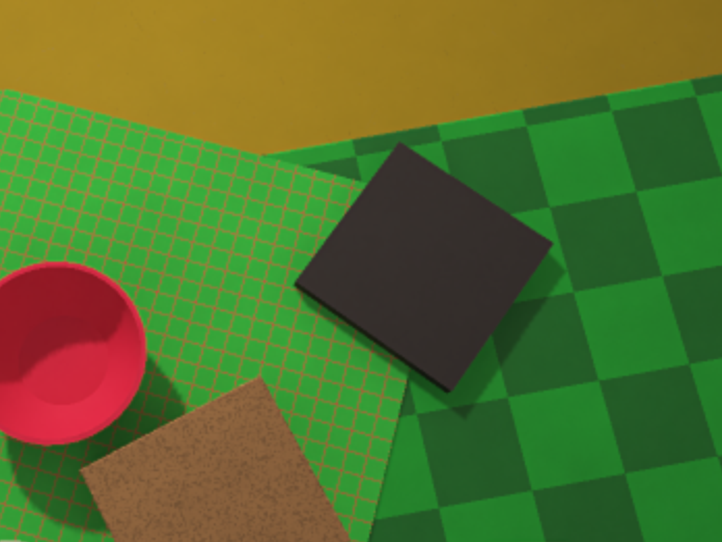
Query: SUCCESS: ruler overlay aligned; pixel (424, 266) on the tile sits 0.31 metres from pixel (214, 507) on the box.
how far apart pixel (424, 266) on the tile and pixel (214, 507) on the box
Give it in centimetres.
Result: 31
